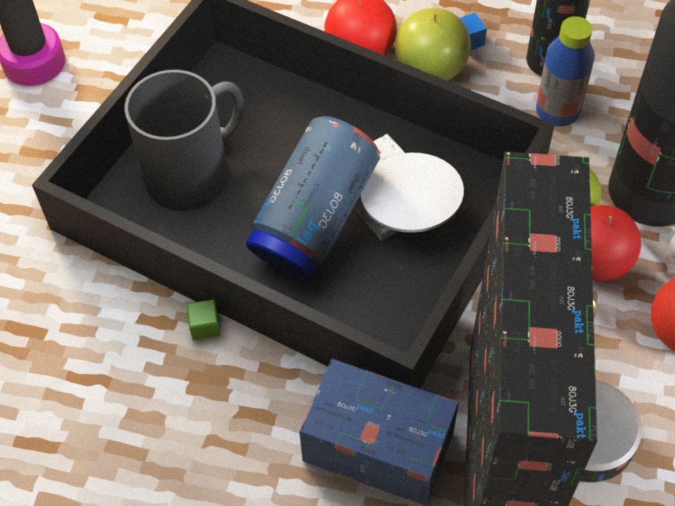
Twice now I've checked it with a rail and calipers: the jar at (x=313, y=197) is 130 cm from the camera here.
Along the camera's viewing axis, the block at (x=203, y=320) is 130 cm out.
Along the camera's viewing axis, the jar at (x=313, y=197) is 130 cm out.
